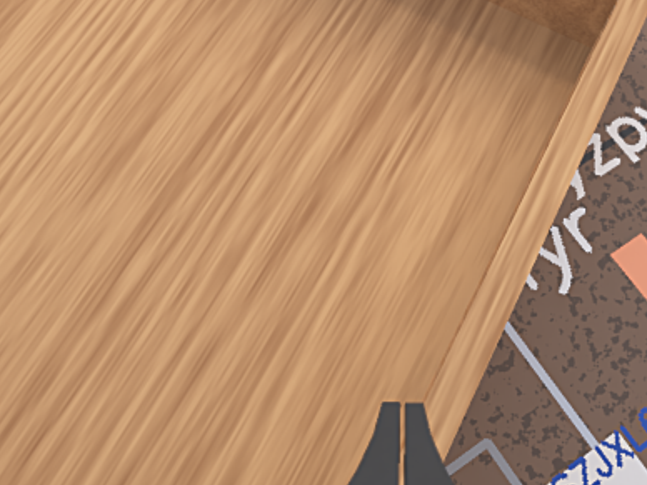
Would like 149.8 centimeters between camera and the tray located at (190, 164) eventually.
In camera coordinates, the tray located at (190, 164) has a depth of 21.3 centimeters.
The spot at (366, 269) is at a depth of 20.3 centimeters.
